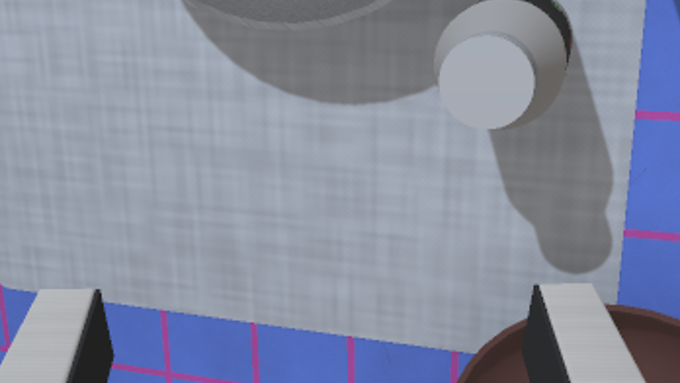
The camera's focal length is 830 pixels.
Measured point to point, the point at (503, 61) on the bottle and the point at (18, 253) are 332 mm apart.
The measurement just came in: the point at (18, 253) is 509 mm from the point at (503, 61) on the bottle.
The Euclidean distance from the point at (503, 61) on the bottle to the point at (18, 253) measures 509 mm.
